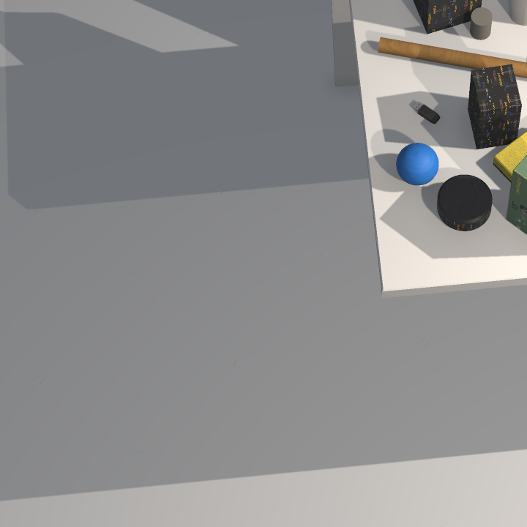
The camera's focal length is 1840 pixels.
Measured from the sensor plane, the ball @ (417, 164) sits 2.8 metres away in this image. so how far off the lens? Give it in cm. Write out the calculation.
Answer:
Distance ≈ 280.0 cm (your figure)
There's nothing to calculate: the depth is 280.0 cm.
